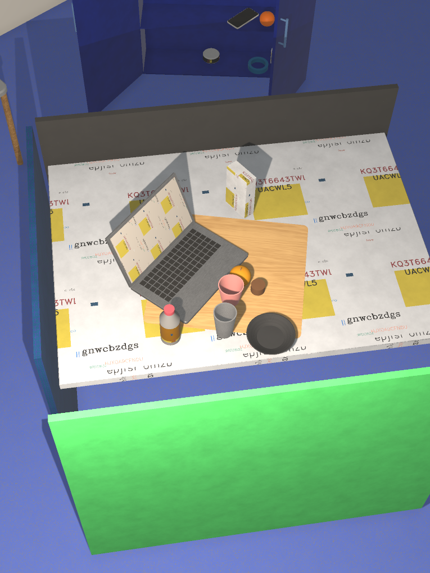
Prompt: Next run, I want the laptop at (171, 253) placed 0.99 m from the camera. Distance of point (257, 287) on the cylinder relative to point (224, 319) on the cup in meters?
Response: 0.15 m

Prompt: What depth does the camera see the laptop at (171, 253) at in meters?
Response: 2.66 m

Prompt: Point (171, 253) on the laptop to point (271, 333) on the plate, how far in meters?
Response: 0.41 m

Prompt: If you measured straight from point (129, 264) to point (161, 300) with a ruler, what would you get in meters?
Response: 0.14 m

